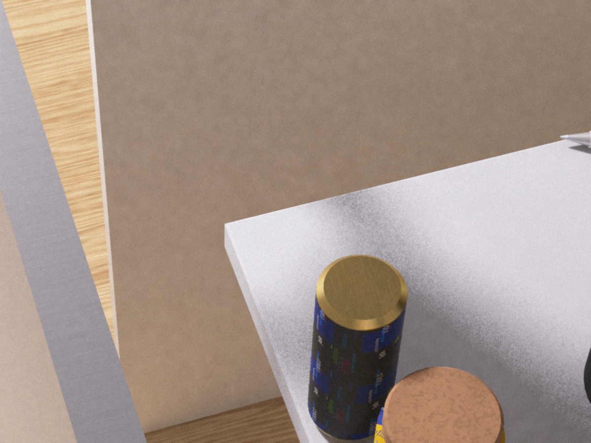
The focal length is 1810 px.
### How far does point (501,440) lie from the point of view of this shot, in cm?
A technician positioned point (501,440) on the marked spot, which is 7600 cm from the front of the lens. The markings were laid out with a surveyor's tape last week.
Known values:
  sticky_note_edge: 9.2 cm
It looks closer to 102.8 cm, so I'd double-check that 7600 cm.

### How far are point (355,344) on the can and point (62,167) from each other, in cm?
About 136.5 cm, straight-line.

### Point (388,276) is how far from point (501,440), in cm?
Close to 11.3 cm.

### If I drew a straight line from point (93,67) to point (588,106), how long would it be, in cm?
It's about 56.3 cm.

